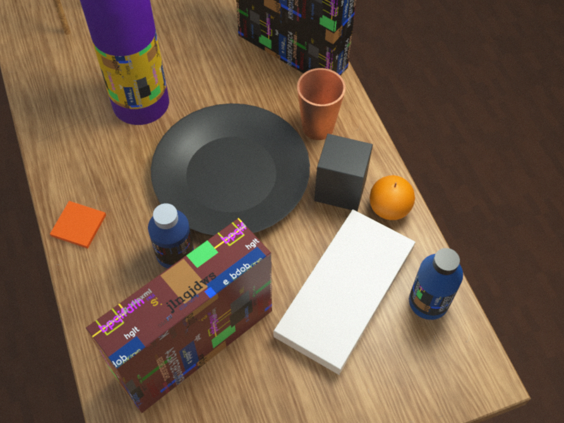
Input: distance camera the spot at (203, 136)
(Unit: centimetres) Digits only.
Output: 113.8
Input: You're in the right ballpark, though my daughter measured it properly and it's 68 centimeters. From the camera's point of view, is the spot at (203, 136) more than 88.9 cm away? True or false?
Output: false
